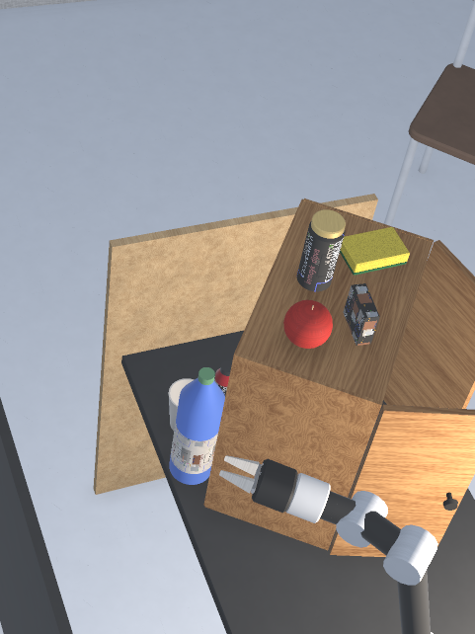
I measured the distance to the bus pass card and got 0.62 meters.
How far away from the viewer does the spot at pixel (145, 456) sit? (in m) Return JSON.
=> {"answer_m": 3.1}
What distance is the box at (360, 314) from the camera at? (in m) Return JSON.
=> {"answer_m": 2.01}
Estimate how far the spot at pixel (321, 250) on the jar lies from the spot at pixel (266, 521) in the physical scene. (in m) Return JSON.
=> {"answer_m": 0.61}
